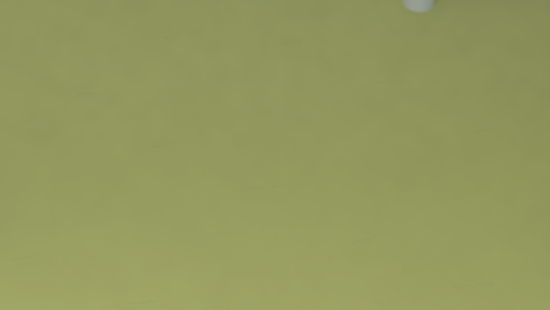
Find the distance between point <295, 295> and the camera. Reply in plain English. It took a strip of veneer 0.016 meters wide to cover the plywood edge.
Depth: 2.69 meters.
